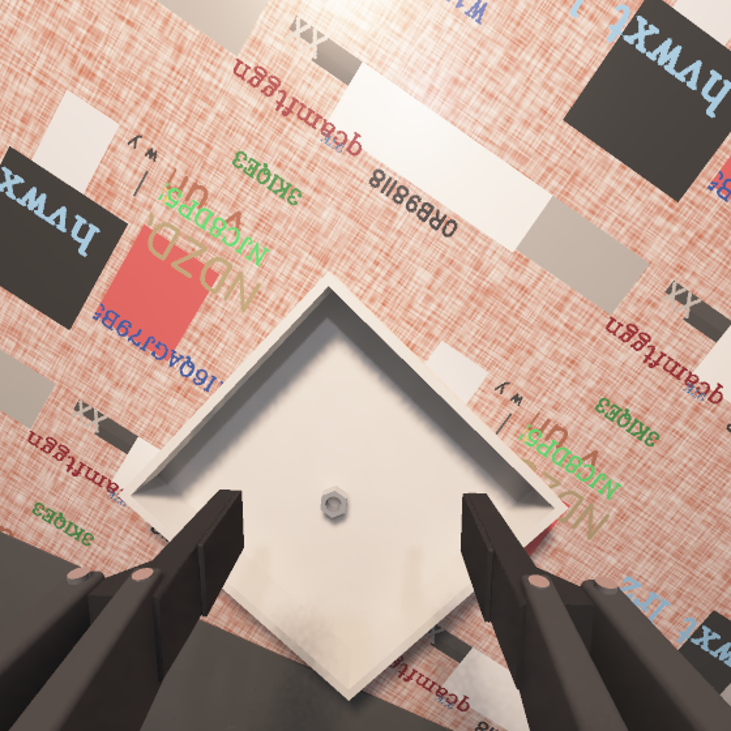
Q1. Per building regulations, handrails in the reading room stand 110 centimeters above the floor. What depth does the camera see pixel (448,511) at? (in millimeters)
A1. about 284 millimetres

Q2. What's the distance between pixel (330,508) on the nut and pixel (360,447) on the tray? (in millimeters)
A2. about 44 millimetres

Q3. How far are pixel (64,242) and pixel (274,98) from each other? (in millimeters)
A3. about 156 millimetres

